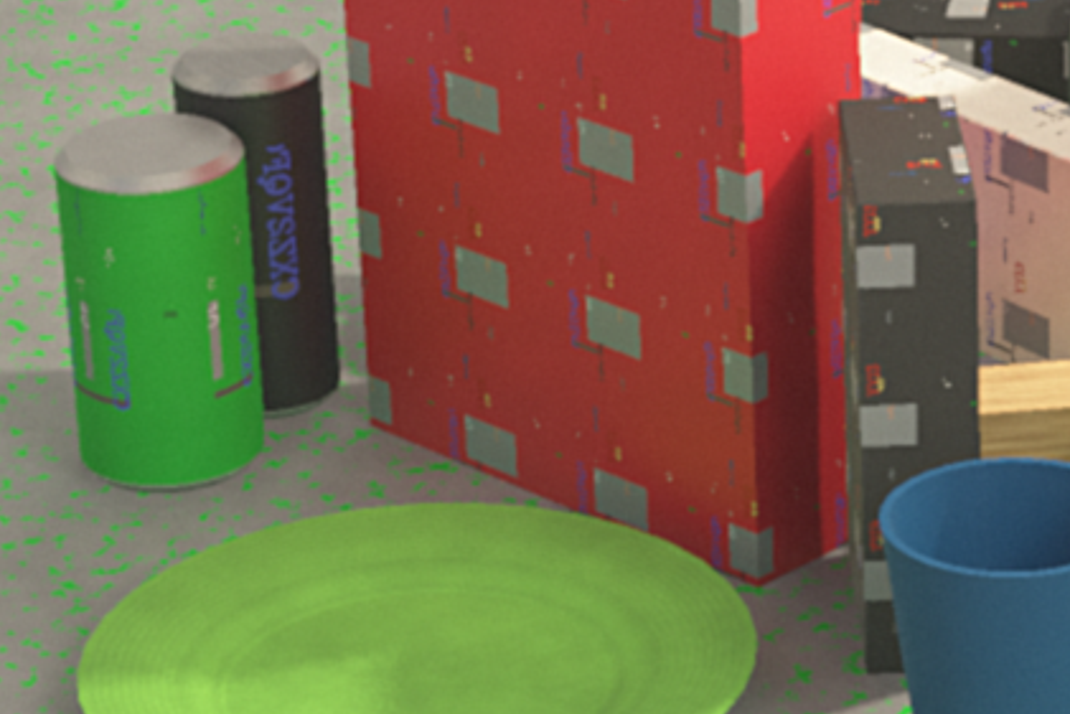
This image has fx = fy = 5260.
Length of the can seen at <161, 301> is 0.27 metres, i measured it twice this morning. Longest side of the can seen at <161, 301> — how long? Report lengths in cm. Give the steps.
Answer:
Actual size ≈ 27.0 cm (given)
No estimate is needed, so the answer is 27.0 cm.
